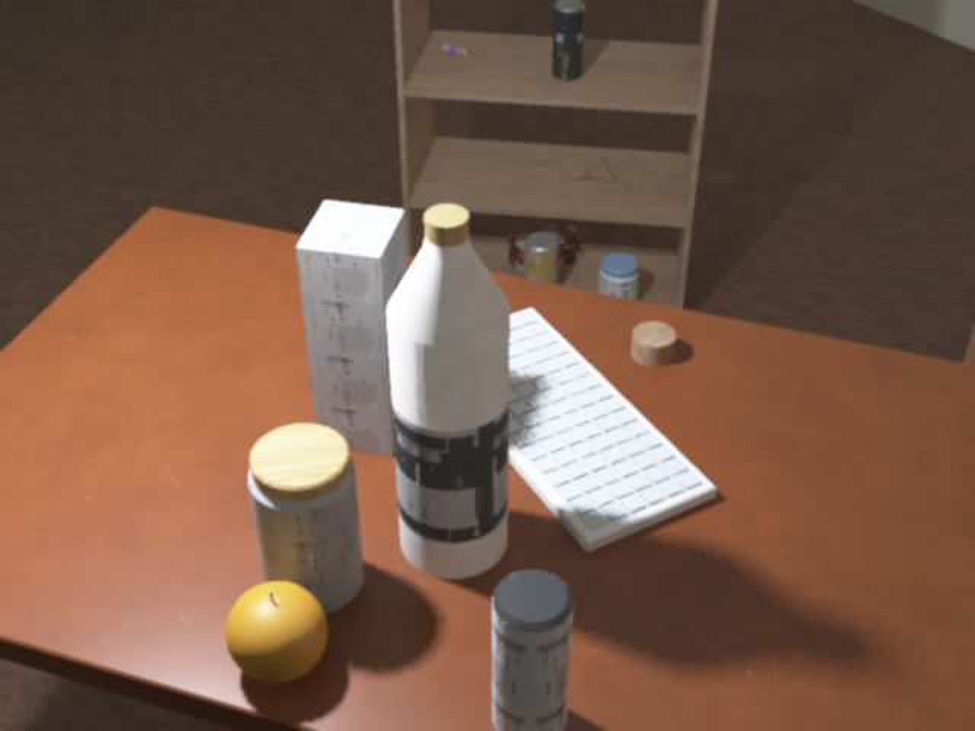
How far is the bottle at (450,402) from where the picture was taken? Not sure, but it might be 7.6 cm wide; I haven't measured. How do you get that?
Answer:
Real size ≈ 8.4 cm
Edge pixels: (392, 391), (508, 391)
Size in the image = 508 − 392 = 116 px
Focal length ≈ 1310 px
Distance = focal length × real size / size in the image = 1310 × 8.4 / 116 = 94.9 cm
